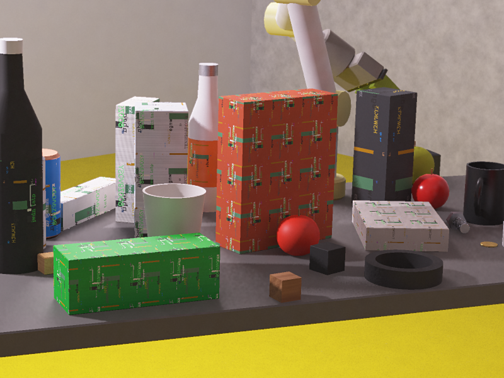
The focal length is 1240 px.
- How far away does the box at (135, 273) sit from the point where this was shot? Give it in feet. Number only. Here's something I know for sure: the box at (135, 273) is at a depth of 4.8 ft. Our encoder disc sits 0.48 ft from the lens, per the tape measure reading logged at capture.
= 4.8
